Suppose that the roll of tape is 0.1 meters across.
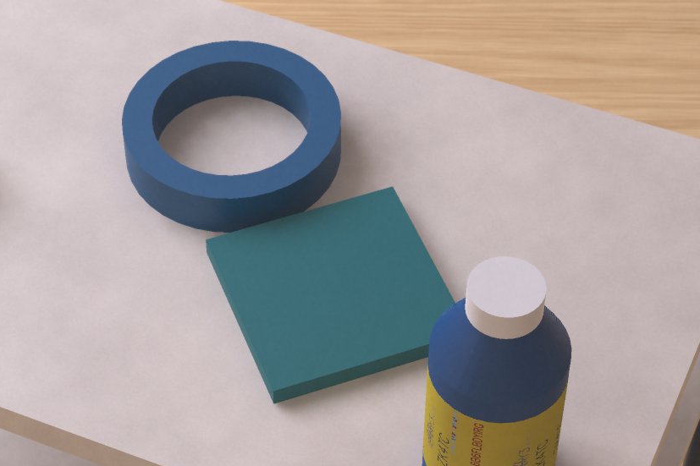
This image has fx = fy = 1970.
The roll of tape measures 0.1 meters across.
